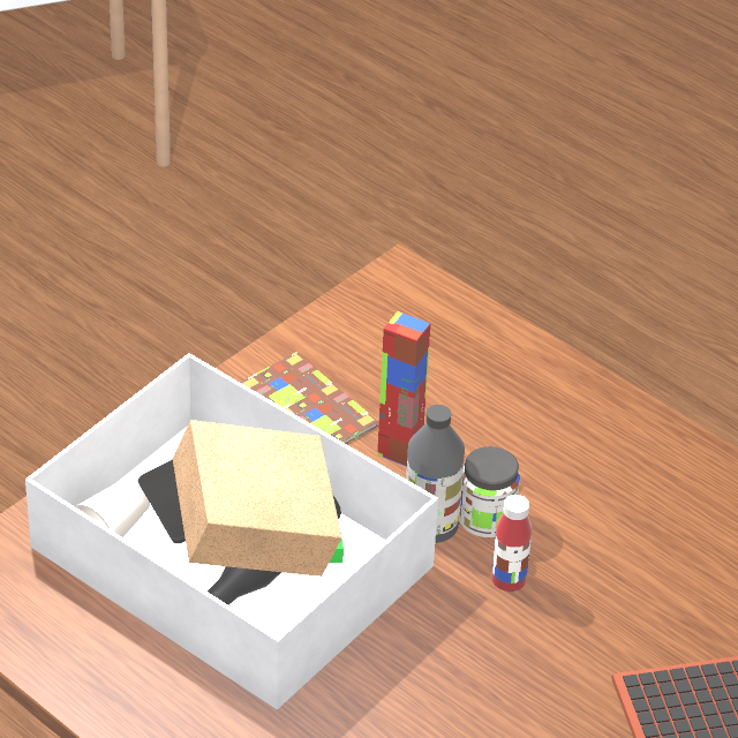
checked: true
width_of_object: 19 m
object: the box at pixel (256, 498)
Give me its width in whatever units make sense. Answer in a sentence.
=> Roughly 19 cm. The 19 m figure must have the wrong number or unit.
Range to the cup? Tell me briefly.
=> Depth: 306 cm.
